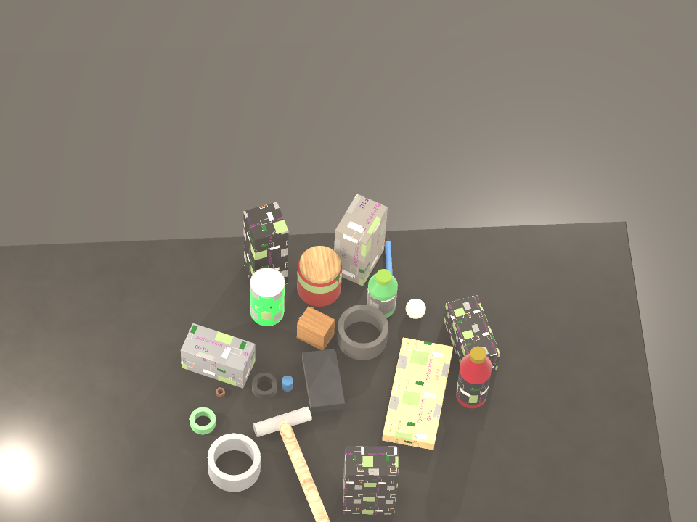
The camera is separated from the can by 4.5 meters.
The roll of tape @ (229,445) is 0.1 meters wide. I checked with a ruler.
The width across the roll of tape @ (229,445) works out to 0.1 meters.
